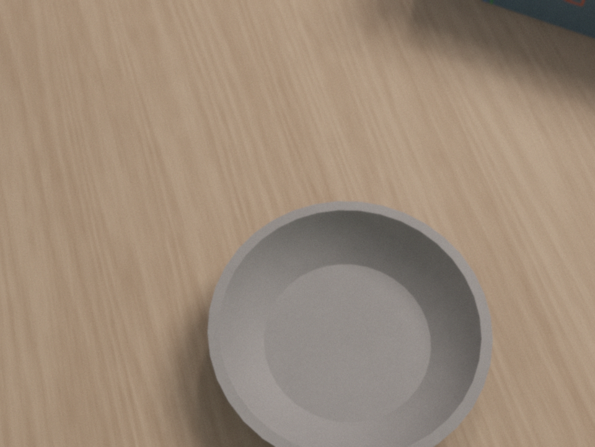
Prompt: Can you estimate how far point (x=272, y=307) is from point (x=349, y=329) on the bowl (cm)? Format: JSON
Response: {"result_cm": 2.3}

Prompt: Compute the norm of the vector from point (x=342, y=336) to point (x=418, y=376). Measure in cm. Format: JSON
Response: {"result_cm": 2.4}

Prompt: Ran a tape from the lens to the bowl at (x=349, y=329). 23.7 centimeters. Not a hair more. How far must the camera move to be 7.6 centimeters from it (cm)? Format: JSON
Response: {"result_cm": 16.1}

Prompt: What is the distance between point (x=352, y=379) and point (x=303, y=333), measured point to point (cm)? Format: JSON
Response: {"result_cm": 1.9}

